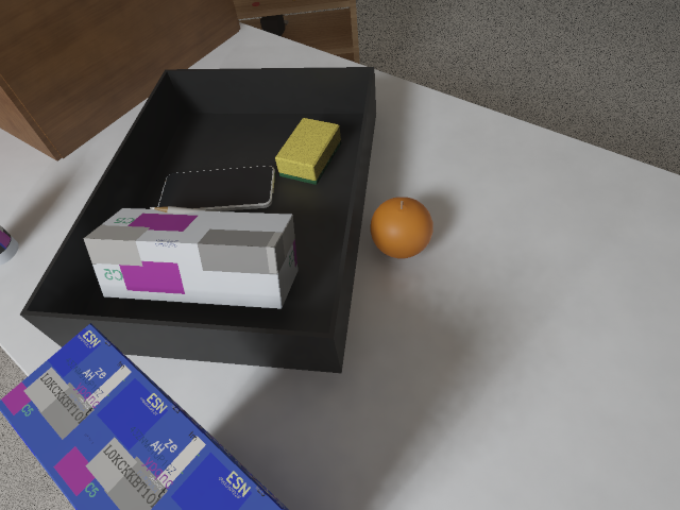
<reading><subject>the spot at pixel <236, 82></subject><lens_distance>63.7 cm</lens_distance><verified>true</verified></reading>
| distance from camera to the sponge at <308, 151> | 56.9 cm. |
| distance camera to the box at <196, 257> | 43.3 cm. |
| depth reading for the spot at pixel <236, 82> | 63.7 cm. |
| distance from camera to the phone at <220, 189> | 57.8 cm. |
